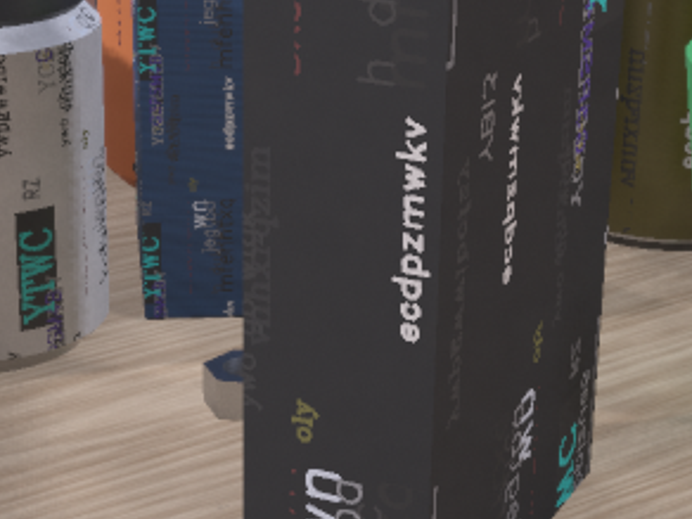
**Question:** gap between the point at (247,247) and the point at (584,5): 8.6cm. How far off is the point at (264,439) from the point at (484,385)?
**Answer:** 4.3cm

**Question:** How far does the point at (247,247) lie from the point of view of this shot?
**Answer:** 35.8cm

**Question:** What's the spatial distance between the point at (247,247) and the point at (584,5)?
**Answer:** 8.6cm

